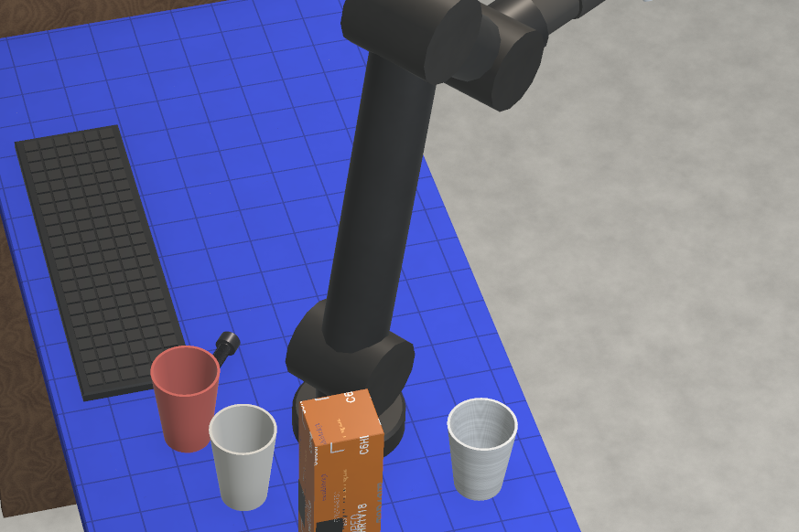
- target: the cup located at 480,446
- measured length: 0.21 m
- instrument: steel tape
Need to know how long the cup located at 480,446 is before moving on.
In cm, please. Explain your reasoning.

Physical size ≈ 21.0 cm (your figure)
No estimate is needed, so the answer is 21.0 cm.
